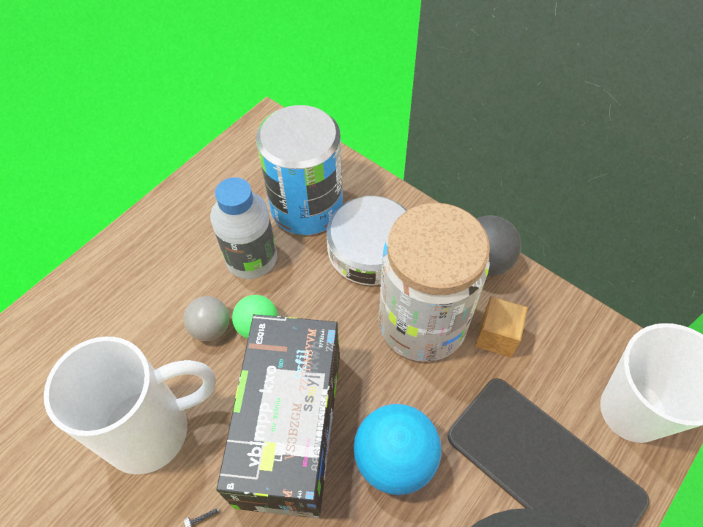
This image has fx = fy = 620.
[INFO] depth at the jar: 0.435 metres
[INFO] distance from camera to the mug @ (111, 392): 0.505 metres
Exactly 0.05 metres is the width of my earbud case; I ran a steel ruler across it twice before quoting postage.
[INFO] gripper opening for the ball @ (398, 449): 0.064 metres
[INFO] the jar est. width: 0.075 metres
